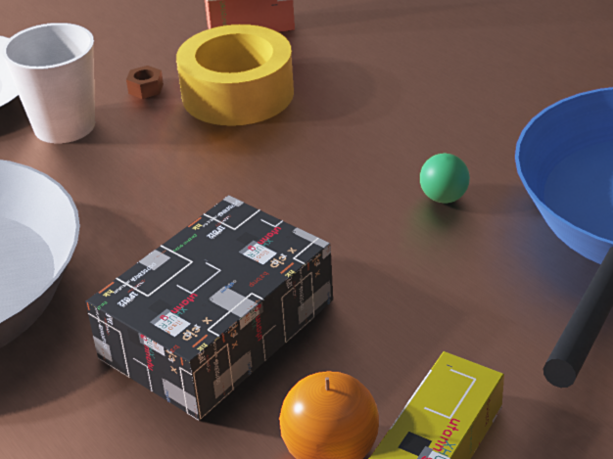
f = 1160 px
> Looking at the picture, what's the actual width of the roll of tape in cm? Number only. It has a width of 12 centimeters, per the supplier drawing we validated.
12
